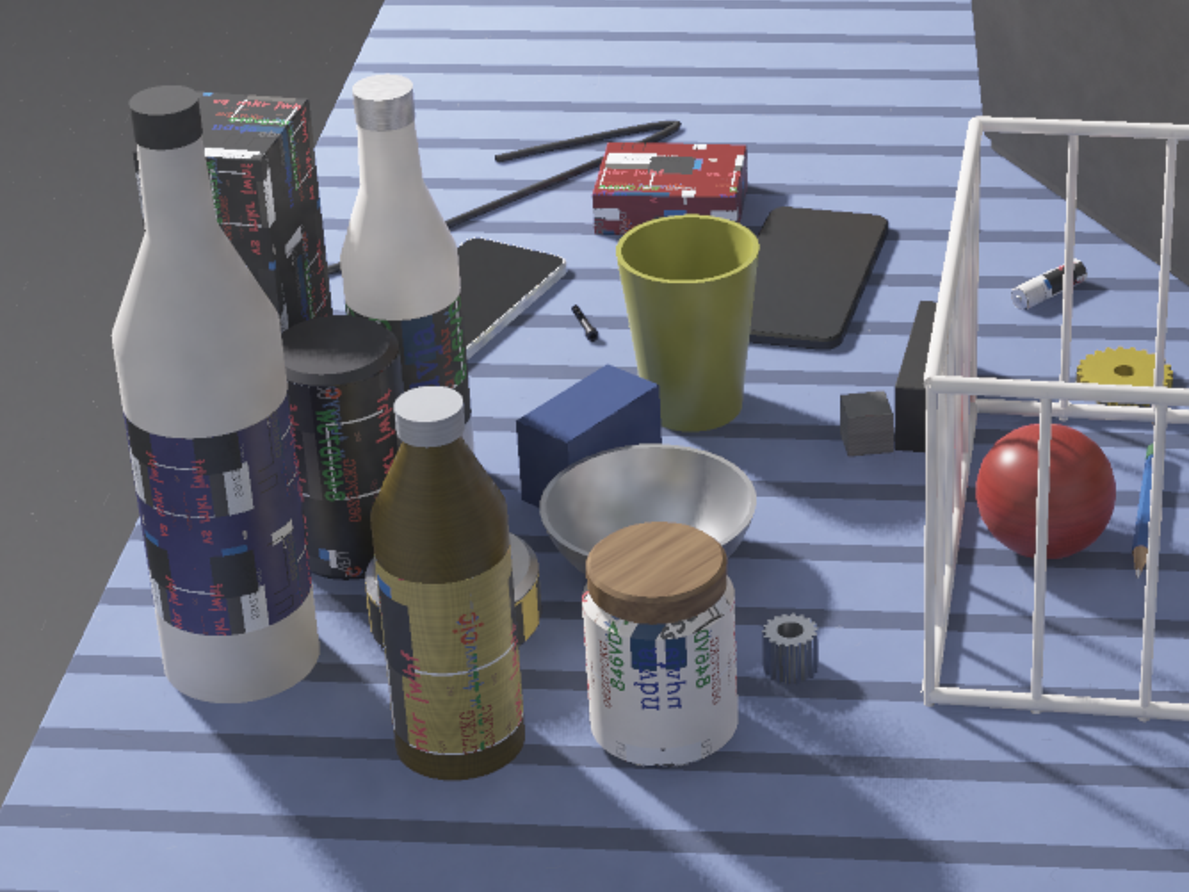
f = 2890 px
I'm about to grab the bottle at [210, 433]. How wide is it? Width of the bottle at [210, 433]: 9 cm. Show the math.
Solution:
Actual span ≈ 9.0 cm, as given
So the width is 9.0 cm.
